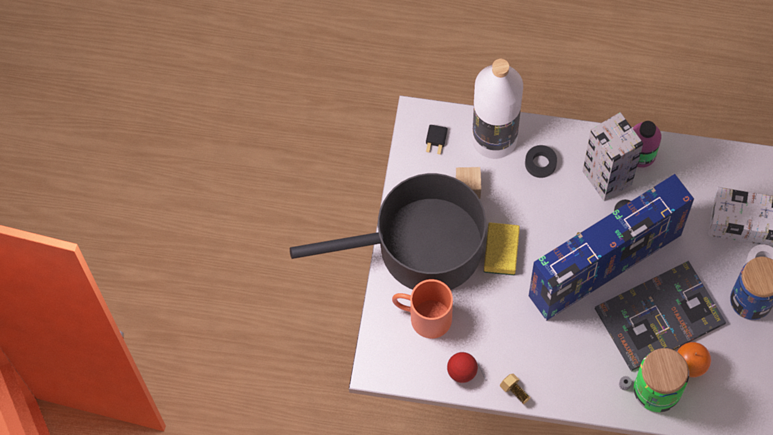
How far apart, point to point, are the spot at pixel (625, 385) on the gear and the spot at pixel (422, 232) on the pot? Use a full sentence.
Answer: Between the spot at pixel (625, 385) on the gear and the spot at pixel (422, 232) on the pot, the distance is 1.6 ft.
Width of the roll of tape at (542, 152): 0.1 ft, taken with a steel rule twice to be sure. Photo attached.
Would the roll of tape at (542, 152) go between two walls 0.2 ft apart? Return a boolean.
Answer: true
